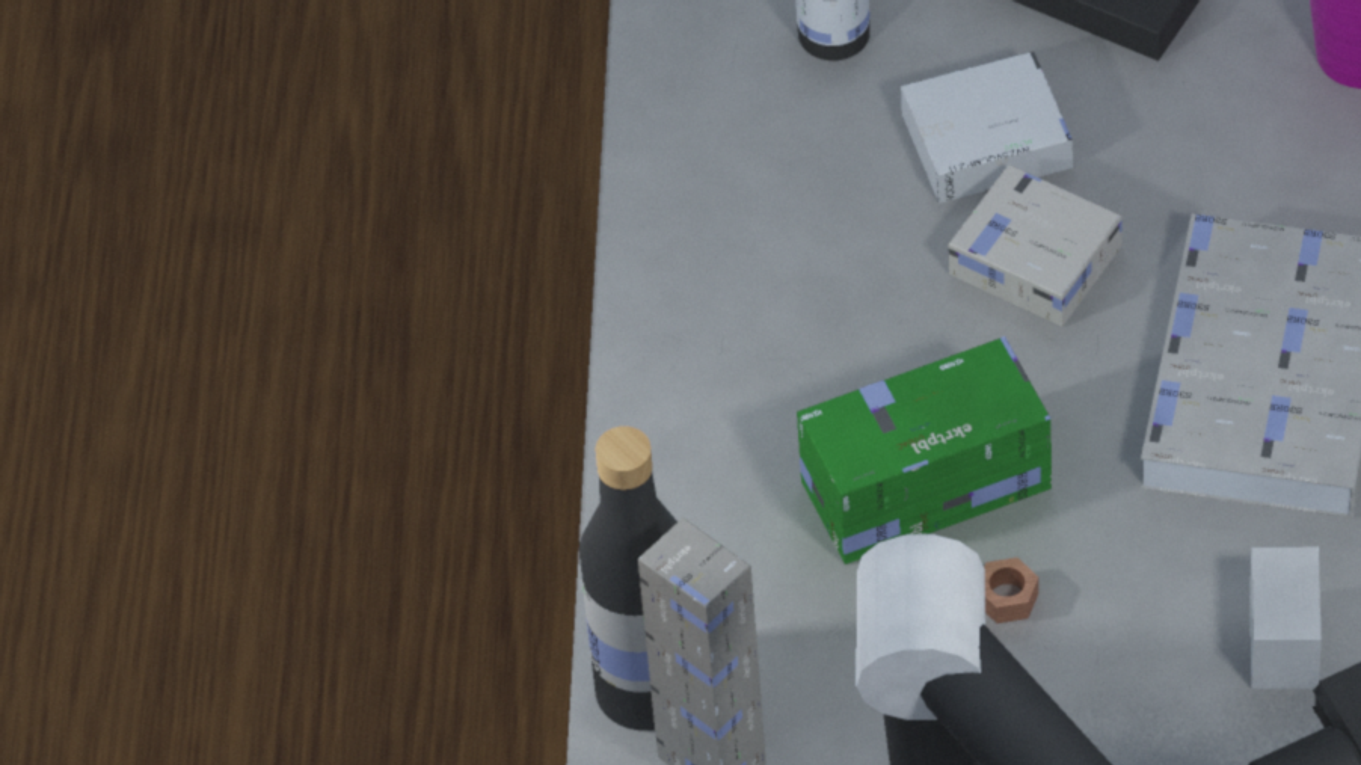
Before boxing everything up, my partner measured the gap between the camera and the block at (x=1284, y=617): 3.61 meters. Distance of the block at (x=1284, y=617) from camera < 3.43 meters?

Nope

